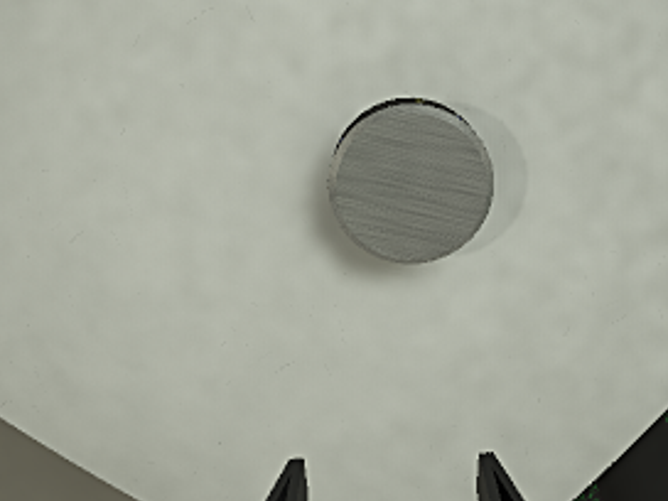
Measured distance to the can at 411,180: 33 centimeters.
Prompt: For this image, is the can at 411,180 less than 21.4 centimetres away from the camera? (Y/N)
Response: N

